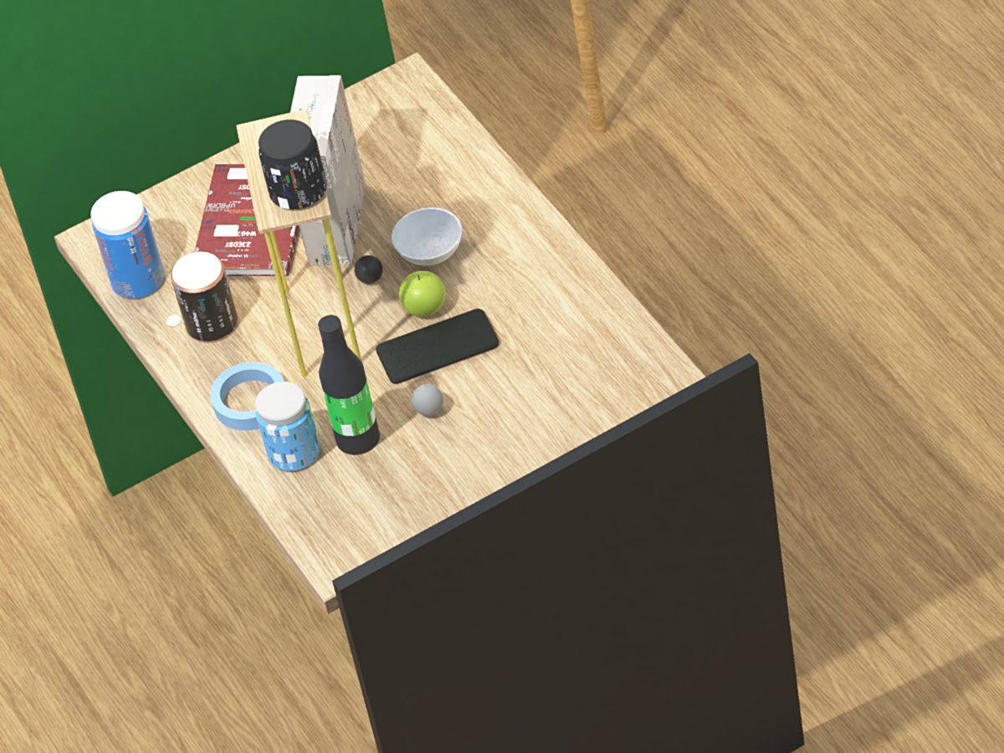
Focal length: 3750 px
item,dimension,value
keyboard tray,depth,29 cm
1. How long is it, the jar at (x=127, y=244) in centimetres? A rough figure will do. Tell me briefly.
16 cm.
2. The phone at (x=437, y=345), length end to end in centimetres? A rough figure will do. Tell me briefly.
close to 16 cm
